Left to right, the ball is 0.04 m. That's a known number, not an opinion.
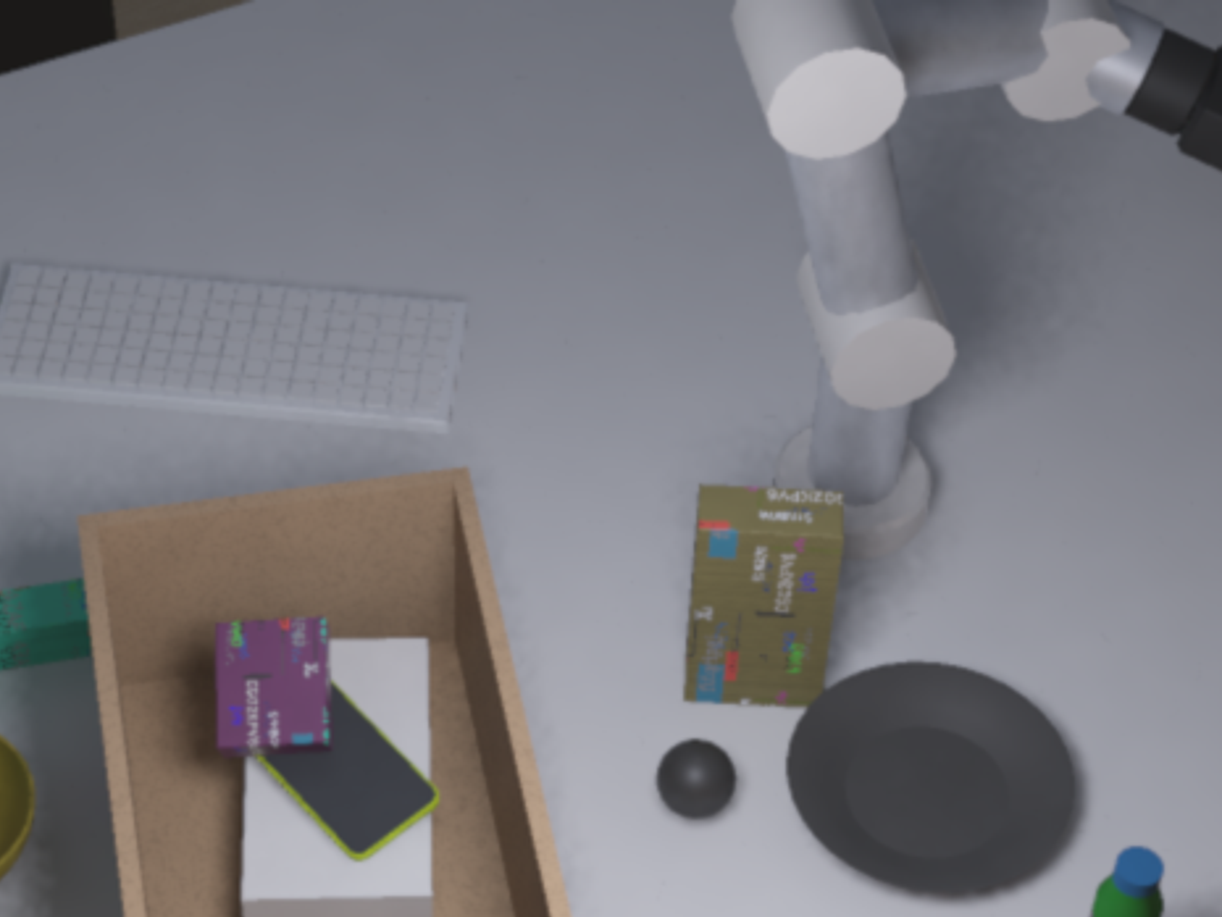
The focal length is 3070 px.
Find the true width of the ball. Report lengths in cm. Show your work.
Physical span ~ 4.0 cm (as stated)
Answer: 4.0 cm
